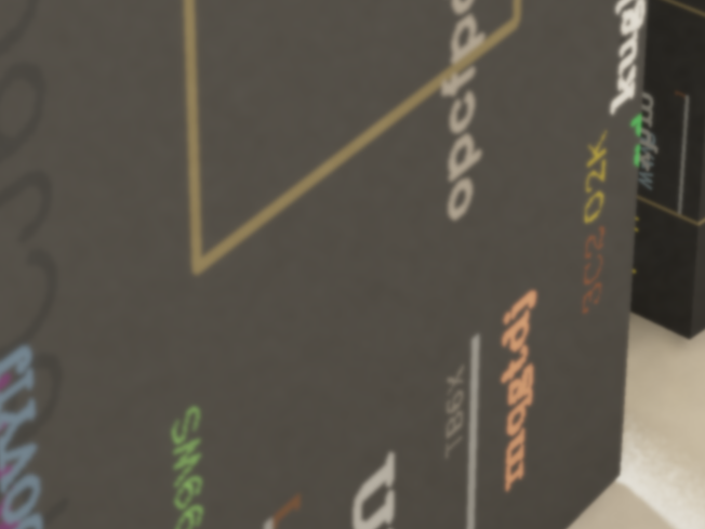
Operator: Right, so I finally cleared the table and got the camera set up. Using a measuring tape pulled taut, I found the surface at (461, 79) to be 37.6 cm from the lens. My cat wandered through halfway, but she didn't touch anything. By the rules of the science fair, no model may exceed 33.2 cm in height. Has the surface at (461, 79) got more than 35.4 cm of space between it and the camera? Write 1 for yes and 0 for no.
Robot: 1
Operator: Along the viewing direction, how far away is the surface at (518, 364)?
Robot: ~41.4 cm
